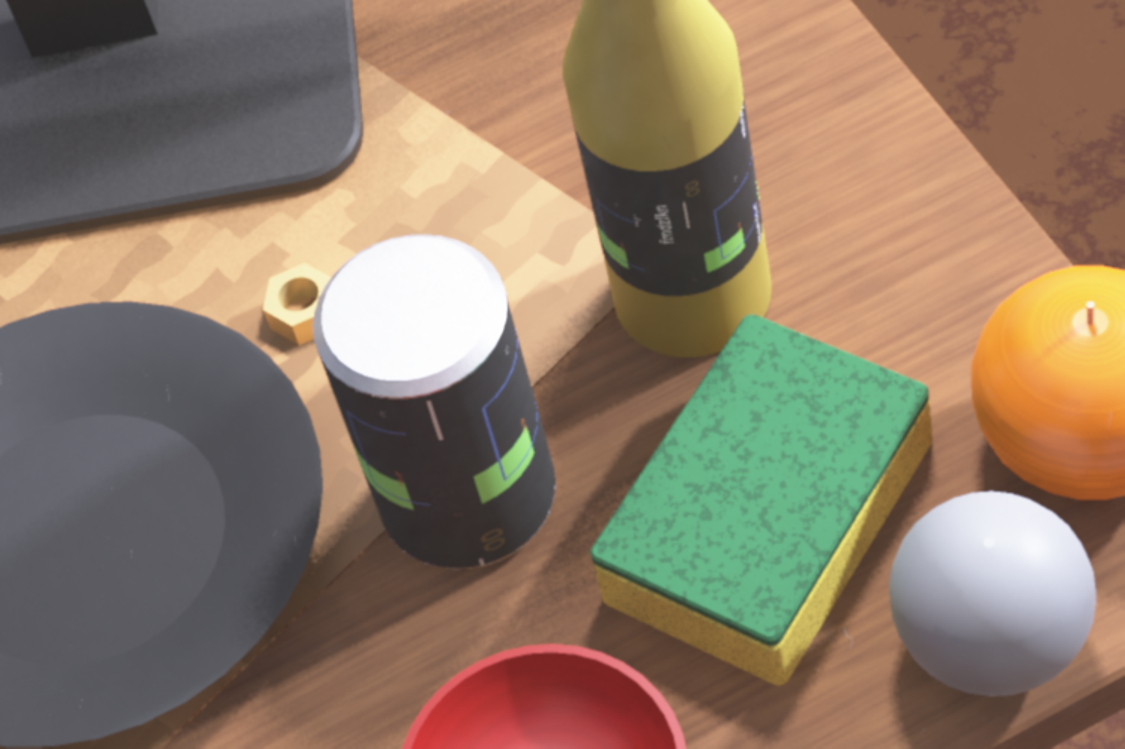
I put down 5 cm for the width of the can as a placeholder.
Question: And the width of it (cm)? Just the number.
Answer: 6.3

